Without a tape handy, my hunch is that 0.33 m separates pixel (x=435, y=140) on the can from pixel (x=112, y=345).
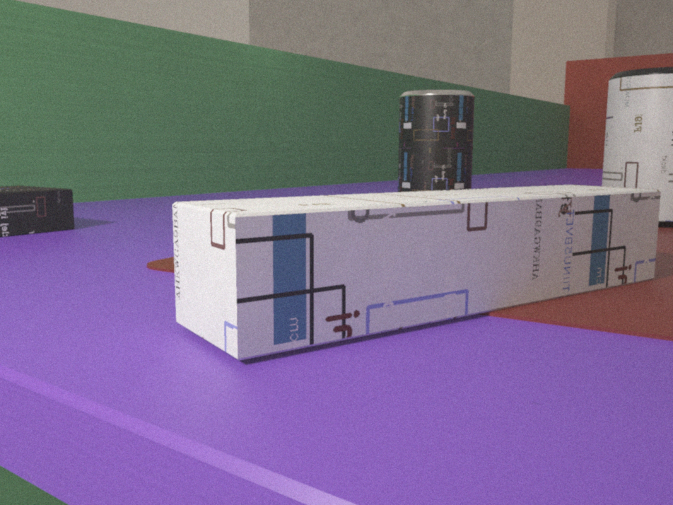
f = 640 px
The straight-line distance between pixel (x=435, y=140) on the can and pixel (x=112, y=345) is 0.48 m.
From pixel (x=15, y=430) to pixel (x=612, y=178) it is 0.434 m.
